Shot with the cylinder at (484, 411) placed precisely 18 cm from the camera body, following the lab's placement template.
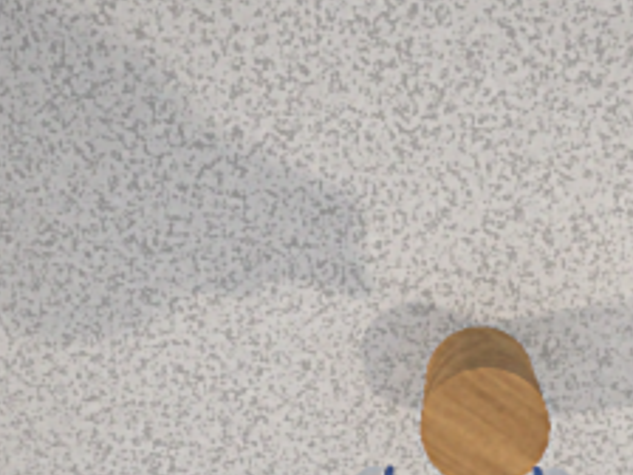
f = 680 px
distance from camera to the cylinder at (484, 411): 18 cm.
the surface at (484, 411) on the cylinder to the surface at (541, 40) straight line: 11.1 cm.
